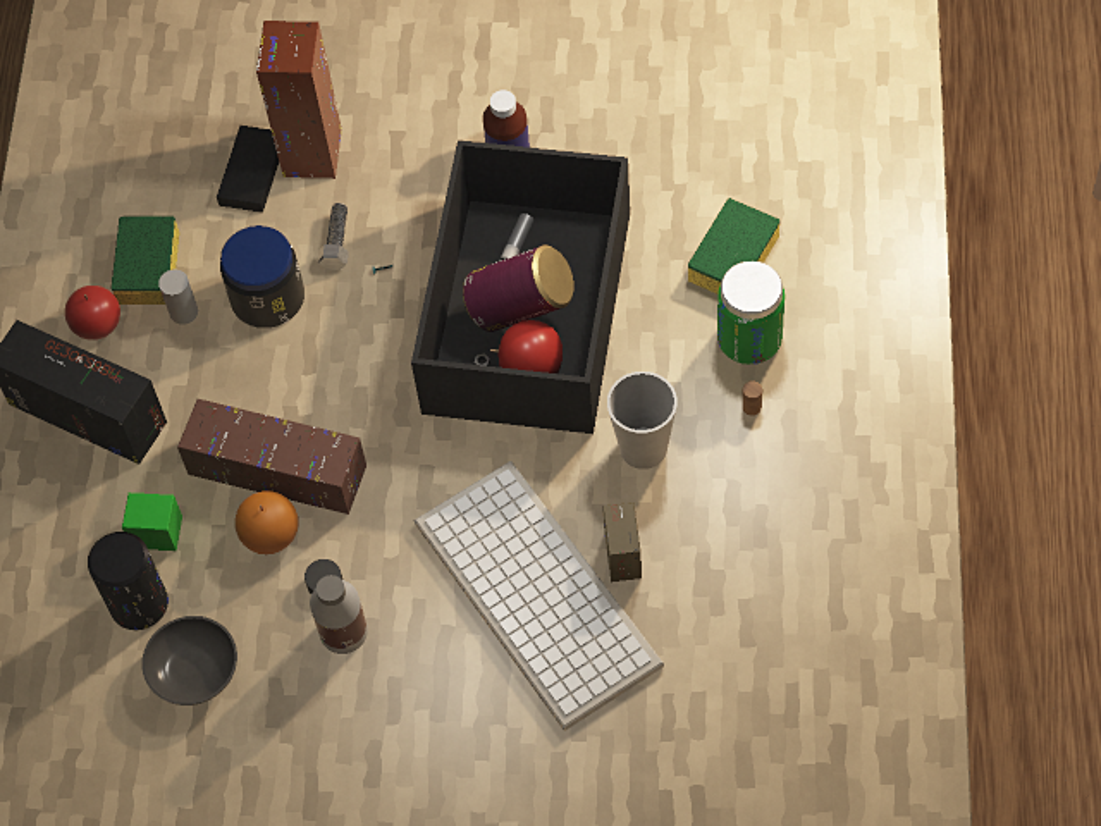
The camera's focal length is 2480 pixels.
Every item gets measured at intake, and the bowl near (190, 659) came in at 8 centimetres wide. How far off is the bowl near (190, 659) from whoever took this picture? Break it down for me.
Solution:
Physical span = 8.0 cm (your figure)
Opposite edges: (143, 660), (236, 660)
Span in the image = 236 - 143 = 93 px
Depth = focal length * physical span / span in the image = 2480 * 8.0 / 93 = 213.3 cm
